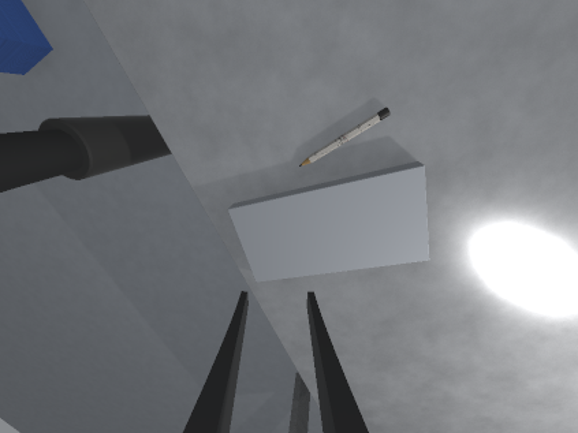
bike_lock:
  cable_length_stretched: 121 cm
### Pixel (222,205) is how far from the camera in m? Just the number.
0.379

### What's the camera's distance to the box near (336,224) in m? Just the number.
0.336

